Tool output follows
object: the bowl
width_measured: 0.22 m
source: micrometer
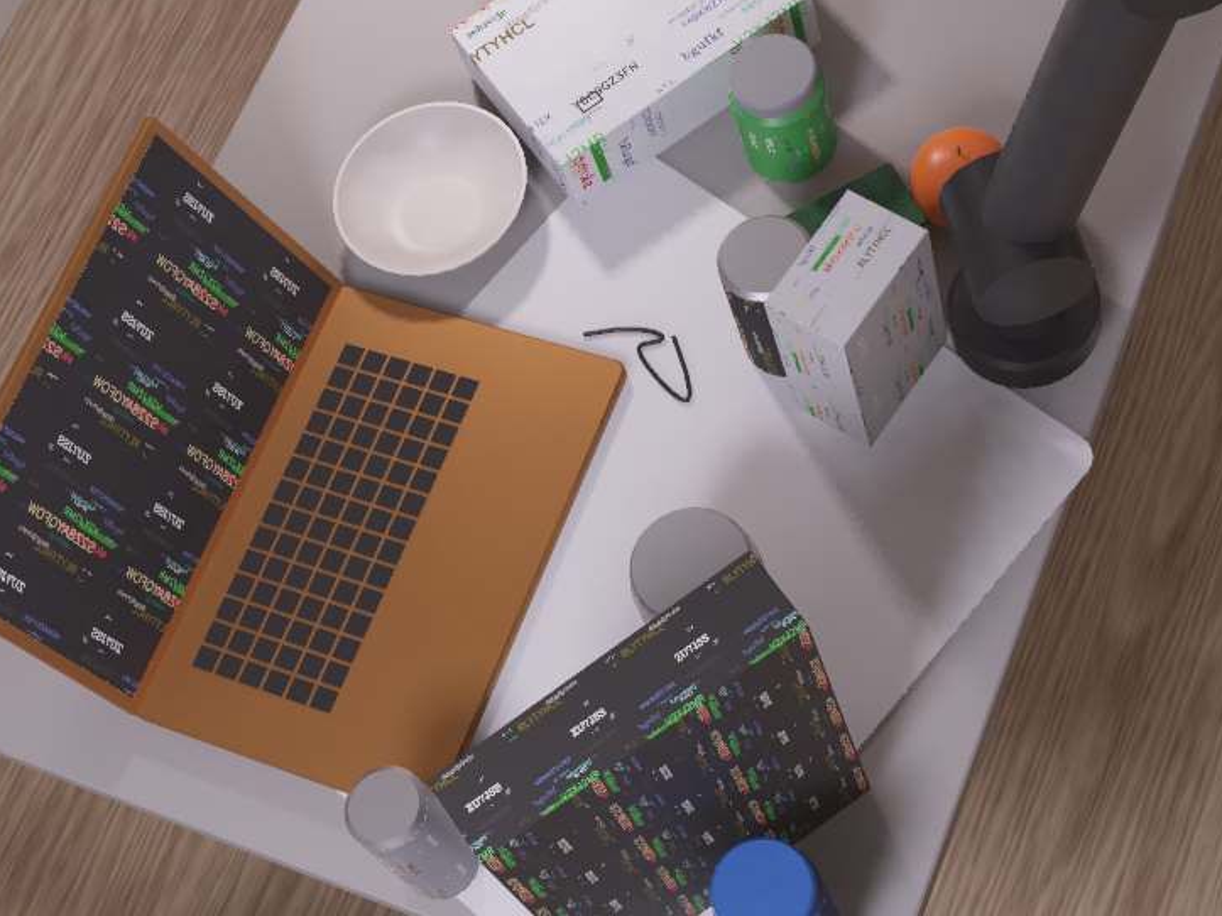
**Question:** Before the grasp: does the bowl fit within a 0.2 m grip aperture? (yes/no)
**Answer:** no

